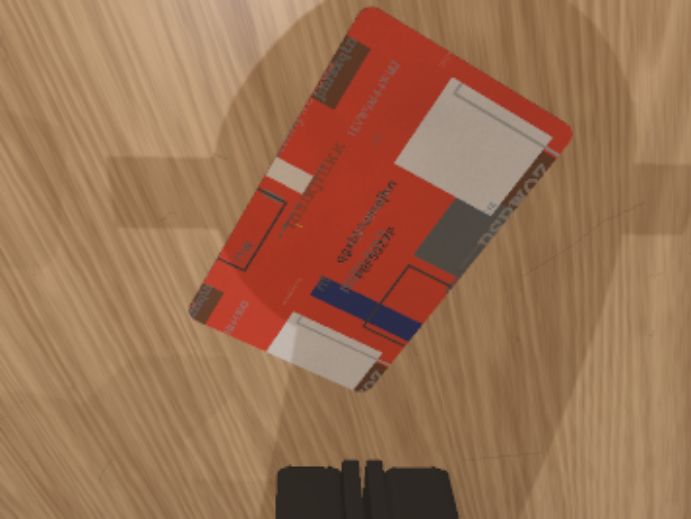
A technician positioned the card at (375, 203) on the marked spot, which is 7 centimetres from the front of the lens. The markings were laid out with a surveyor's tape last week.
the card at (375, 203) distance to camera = 7 centimetres
